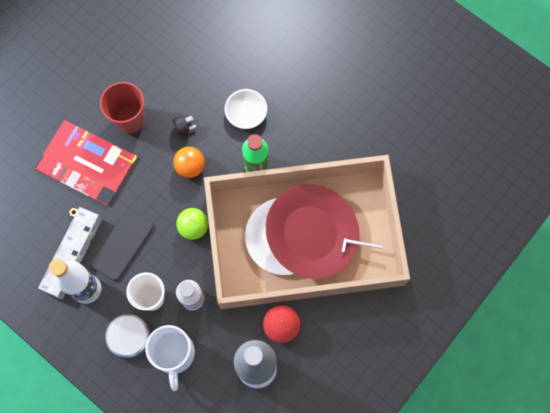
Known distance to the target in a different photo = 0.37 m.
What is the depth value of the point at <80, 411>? The point at <80, 411> is at a depth of 2.36 m.
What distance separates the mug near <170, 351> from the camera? Seen from the camera, the mug near <170, 351> lies at a depth of 1.63 m.
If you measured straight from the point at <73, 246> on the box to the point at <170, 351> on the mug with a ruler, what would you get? The 3D distance between the point at <73, 246> on the box and the point at <170, 351> on the mug comes to 0.29 m.
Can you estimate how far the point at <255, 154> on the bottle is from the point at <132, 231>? The 3D distance between the point at <255, 154> on the bottle and the point at <132, 231> comes to 0.31 m.
